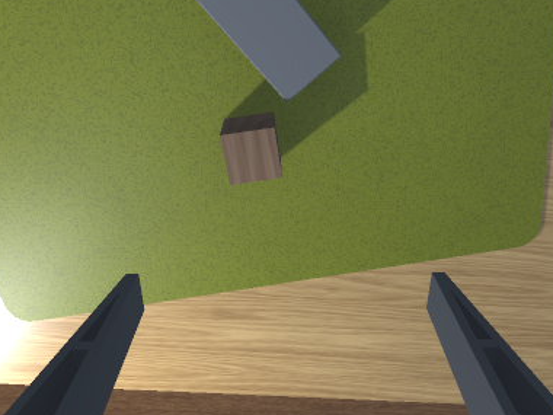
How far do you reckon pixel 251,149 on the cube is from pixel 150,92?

About 7.6 cm apart.

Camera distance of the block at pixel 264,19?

The block at pixel 264,19 sits about 25.3 cm away.

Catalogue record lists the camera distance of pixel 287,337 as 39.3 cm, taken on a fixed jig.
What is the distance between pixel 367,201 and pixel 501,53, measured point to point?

12.9 cm

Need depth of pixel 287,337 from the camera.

According to the information above, 39.3 cm.

